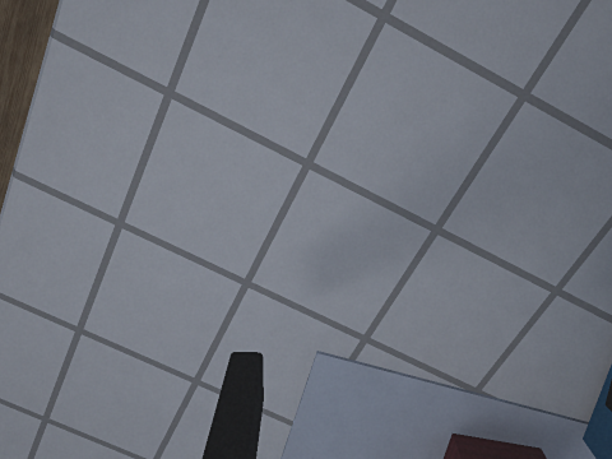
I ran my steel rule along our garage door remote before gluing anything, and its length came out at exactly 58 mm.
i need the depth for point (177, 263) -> 139 mm
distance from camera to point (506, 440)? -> 154 mm
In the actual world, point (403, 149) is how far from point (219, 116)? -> 52 mm
